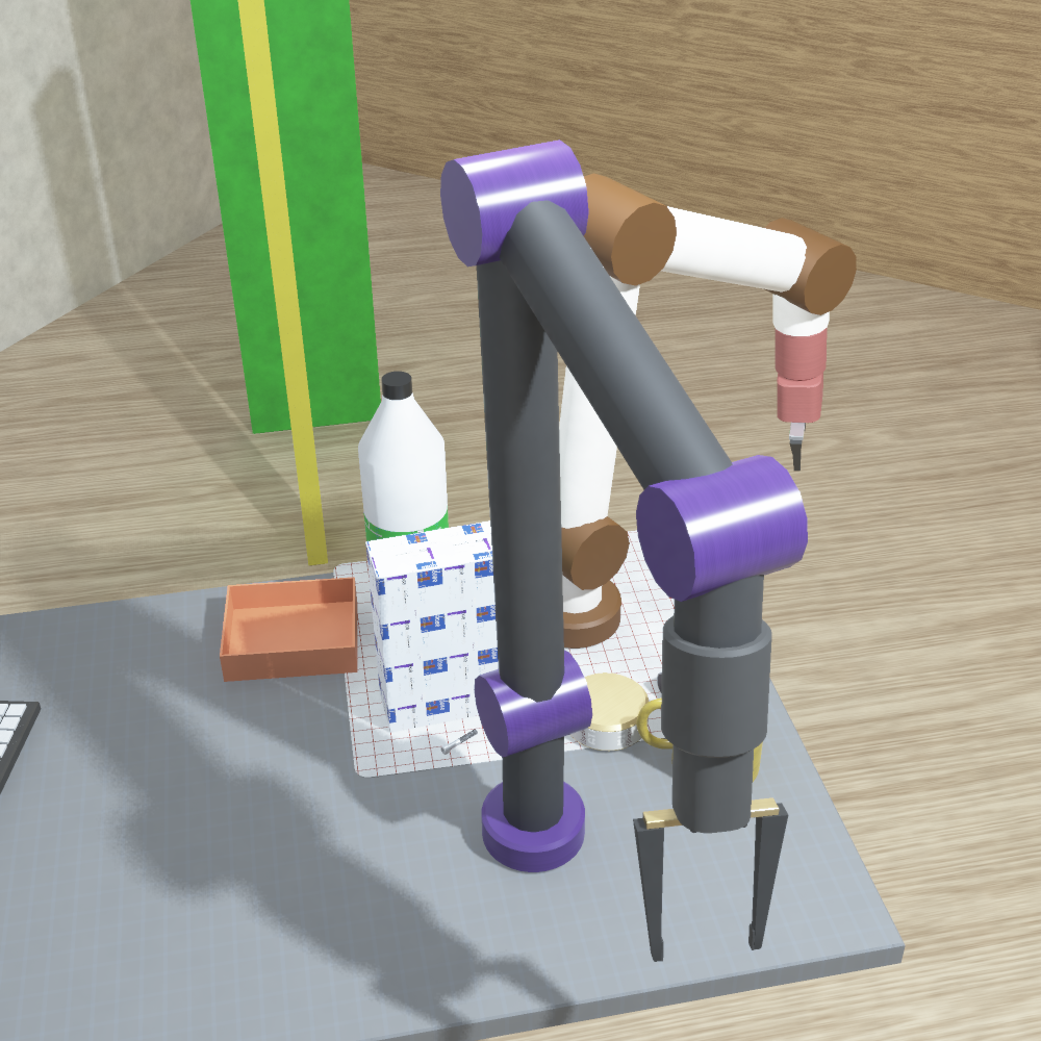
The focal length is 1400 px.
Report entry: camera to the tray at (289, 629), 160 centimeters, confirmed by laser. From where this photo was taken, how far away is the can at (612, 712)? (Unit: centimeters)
144
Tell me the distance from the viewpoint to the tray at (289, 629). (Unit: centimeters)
160
